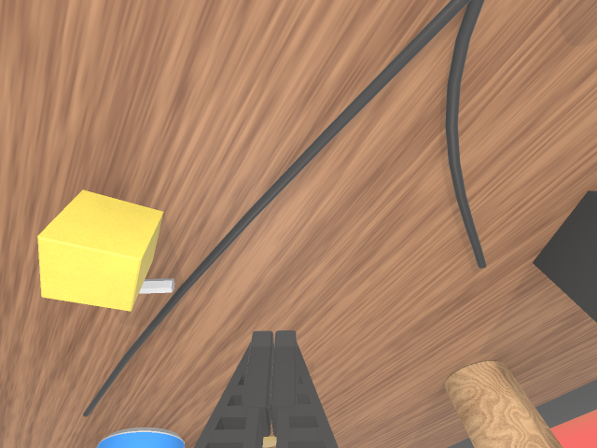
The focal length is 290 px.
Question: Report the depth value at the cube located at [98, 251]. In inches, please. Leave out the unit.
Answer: 3.9

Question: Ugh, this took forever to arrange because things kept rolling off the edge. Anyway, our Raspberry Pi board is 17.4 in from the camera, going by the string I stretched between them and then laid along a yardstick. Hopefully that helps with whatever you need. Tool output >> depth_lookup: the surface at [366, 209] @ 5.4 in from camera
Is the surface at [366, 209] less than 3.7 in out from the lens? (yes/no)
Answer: No.

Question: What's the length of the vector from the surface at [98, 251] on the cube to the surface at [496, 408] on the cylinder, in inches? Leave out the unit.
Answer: 11.1

